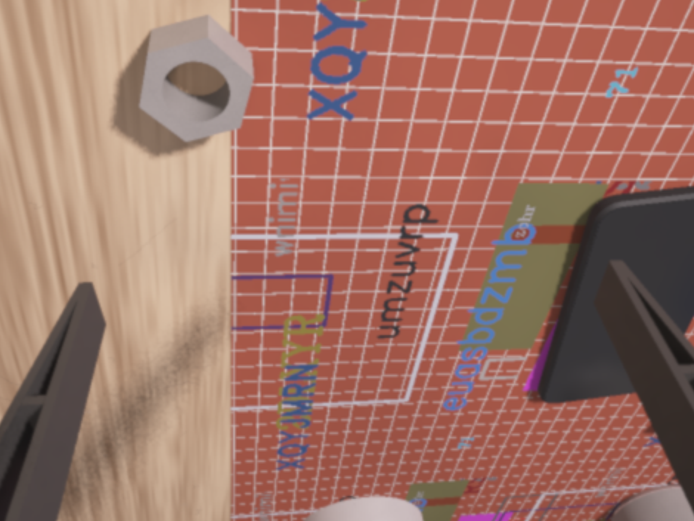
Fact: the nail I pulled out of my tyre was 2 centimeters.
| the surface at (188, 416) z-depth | 35 centimeters. |
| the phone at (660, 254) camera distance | 30.2 centimeters. |
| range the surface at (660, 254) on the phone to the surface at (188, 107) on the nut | 21.6 centimeters. |
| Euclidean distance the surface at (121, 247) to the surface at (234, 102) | 9 centimeters. |
